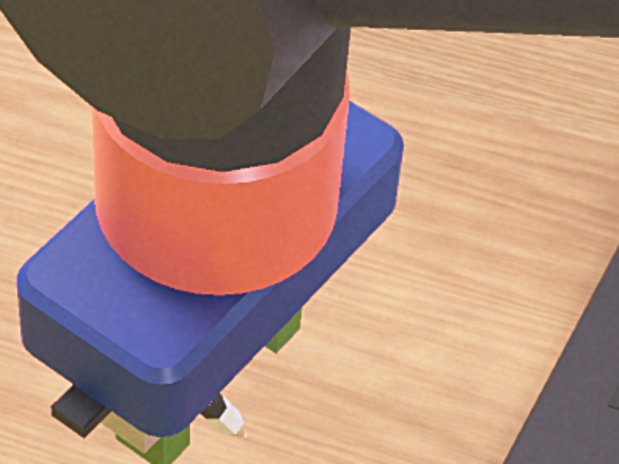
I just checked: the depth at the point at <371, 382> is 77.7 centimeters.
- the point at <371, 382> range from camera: 77.7 centimeters
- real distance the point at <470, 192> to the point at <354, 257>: 5.8 centimeters
